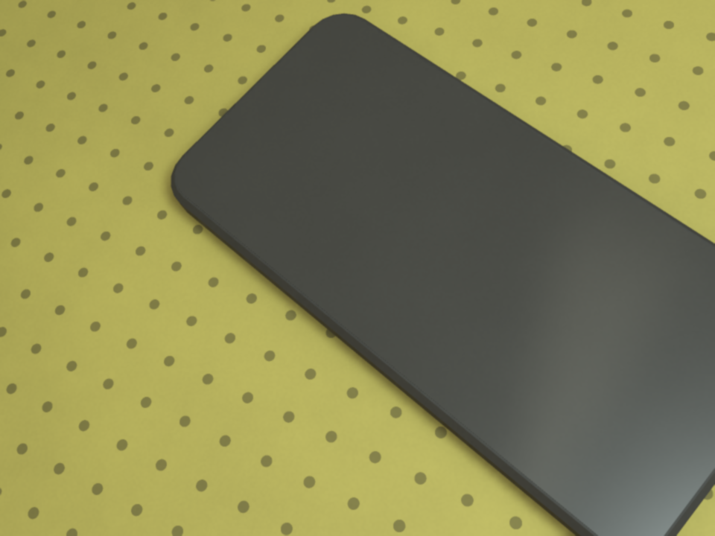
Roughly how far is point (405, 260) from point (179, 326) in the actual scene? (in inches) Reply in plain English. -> Roughly 2.3 inches in a straight line.
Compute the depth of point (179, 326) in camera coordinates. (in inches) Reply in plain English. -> Close to 8.2 inches.
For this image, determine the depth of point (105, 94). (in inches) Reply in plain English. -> That's 9.4 inches.
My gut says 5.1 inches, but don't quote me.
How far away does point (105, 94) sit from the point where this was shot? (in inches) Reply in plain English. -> Depth: 9.4 inches.
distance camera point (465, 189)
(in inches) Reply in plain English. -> Roughly 8 inches.
